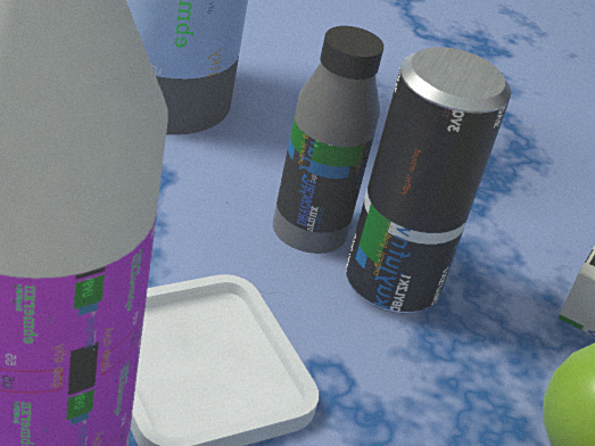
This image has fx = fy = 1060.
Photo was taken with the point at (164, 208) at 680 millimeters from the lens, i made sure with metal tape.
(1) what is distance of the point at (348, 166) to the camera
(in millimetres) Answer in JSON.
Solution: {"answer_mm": 632}
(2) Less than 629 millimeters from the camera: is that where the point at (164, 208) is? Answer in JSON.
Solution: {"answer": false}
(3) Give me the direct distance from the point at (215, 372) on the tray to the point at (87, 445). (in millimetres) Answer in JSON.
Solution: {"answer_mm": 149}
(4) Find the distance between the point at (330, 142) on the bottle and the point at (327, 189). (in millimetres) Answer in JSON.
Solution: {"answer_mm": 34}
